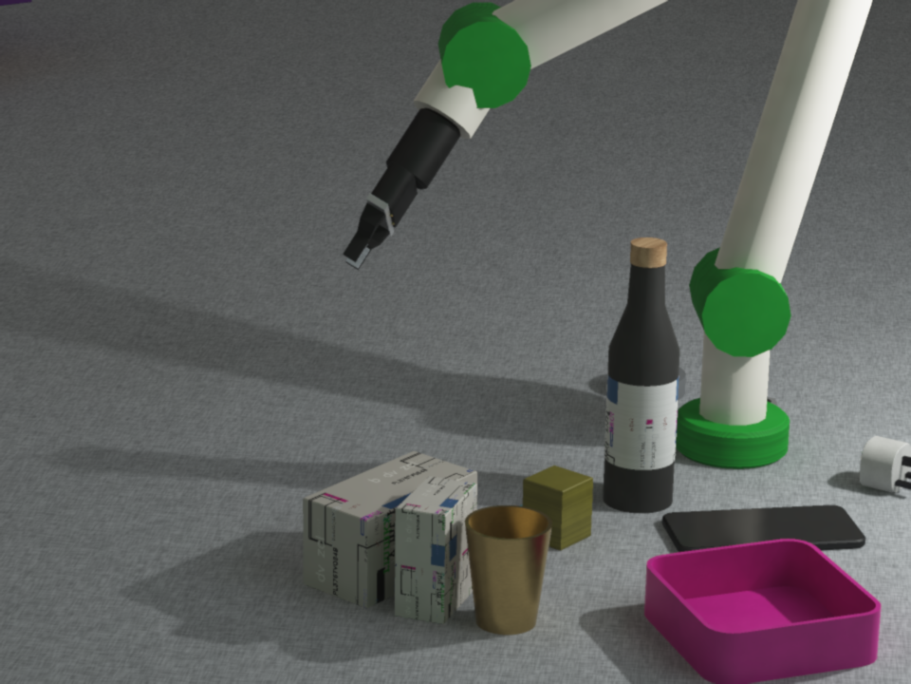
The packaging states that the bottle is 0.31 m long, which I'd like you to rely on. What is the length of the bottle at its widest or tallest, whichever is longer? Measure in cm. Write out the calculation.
Actual size ~ 31.0 cm (as stated)
There's nothing to calculate: the length is 31.0 cm.
